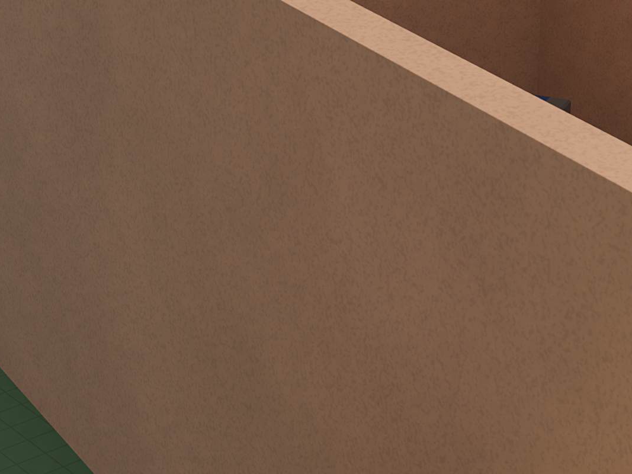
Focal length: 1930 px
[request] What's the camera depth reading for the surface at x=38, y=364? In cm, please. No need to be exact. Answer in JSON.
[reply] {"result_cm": 56}
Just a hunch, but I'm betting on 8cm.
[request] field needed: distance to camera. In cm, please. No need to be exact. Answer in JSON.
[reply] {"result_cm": 56}
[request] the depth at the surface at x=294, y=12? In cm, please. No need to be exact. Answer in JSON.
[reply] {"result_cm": 38}
